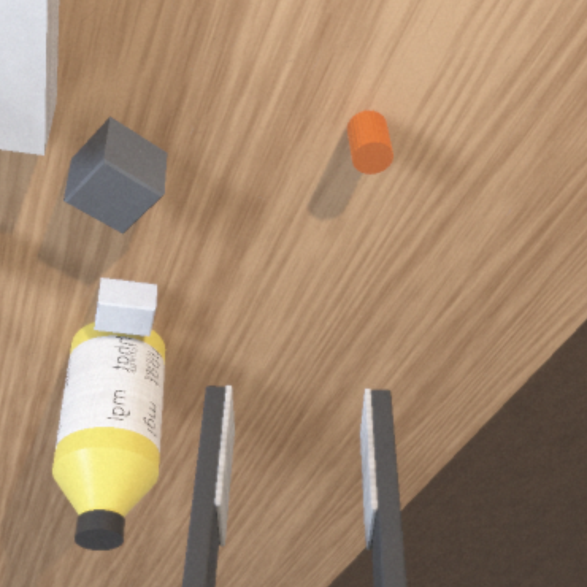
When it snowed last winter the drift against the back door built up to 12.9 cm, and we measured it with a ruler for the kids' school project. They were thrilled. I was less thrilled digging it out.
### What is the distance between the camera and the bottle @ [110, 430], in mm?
525 mm

